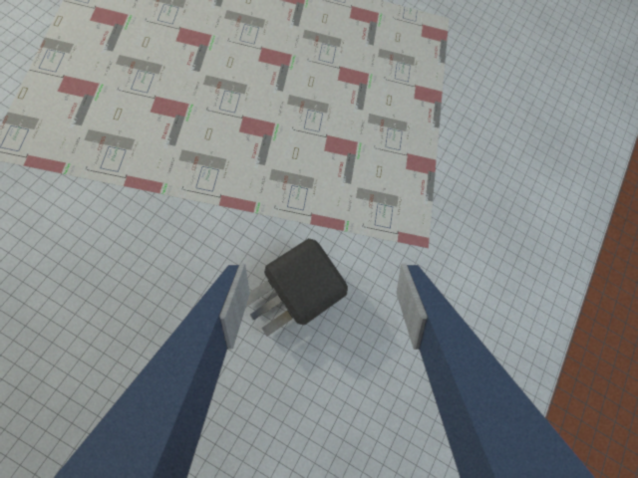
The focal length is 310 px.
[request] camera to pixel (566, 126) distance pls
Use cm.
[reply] Maybe 25.6 cm.
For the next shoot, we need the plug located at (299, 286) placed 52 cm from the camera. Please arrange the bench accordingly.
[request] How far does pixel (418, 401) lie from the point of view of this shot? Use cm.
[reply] Estimated at 19.2 cm.
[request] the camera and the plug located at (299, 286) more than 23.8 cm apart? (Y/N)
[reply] N
